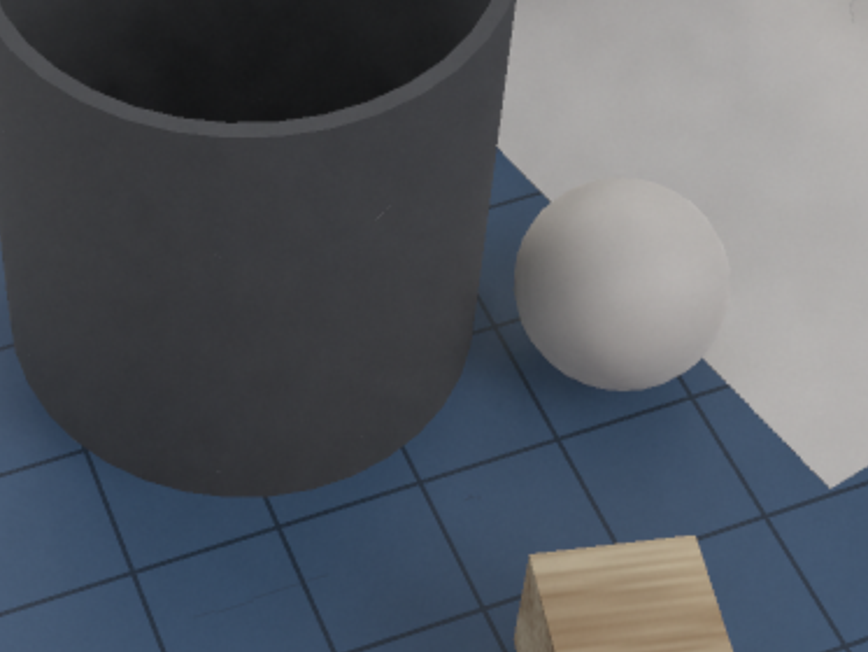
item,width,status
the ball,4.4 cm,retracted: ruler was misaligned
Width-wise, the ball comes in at 3.8 cm.
